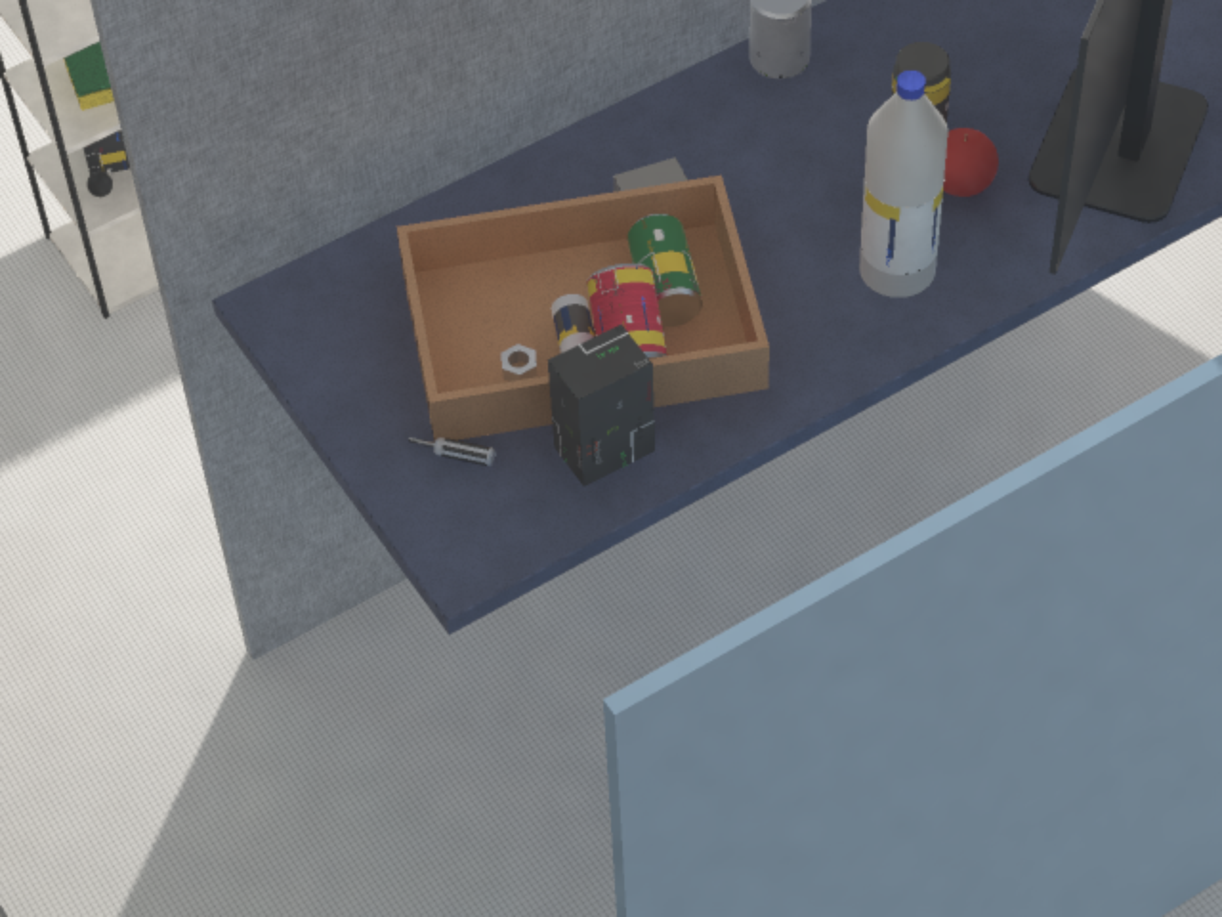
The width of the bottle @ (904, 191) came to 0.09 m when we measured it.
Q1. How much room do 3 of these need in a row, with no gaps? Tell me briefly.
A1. That would be 0.27 m.

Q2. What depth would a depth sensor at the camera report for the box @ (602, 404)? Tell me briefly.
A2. 3.35 m from the camera.

